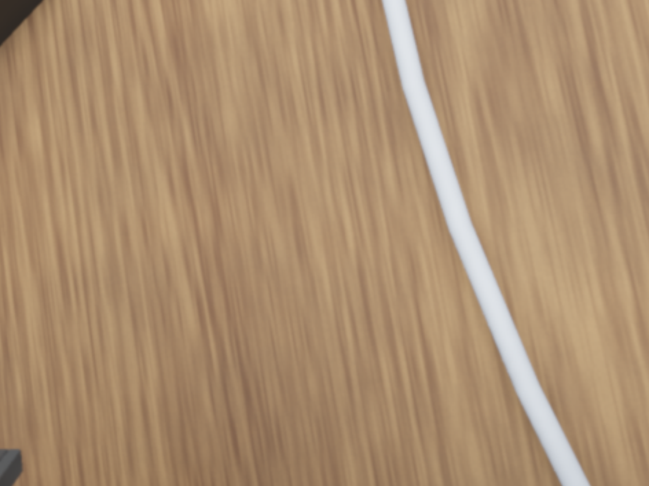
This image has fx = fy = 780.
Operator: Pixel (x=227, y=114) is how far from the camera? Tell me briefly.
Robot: It's roughly 21.3 cm from the lens.
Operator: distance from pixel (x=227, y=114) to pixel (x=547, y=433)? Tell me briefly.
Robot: It comes to 11.5 cm.
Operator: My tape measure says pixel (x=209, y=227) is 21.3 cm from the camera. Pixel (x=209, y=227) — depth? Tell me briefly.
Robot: No need to estimate: it's 21.3 cm.
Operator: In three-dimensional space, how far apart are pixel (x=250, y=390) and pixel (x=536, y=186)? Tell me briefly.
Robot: I get 9 cm.
